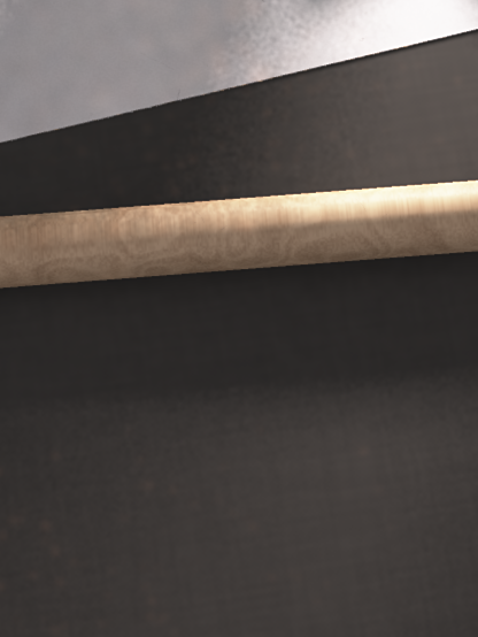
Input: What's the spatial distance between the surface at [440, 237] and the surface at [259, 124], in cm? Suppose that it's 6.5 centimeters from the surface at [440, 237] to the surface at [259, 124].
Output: 6.5 centimeters
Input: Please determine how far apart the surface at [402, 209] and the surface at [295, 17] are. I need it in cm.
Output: 7.6 centimeters
